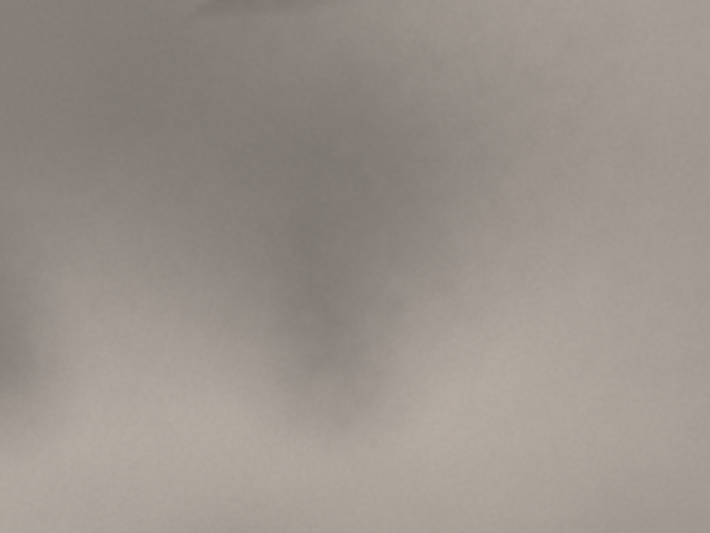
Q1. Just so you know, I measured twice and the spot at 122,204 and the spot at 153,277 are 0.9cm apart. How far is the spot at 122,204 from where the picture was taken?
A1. Depth: 11.1cm.

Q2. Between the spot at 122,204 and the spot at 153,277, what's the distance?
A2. The stated value is 0.9cm.

